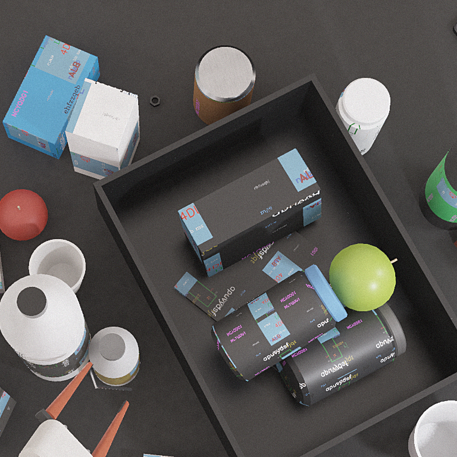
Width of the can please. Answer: 7 cm.
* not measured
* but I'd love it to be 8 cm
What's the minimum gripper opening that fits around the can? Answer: 7 cm.
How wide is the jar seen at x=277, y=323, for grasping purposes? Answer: 7 cm.
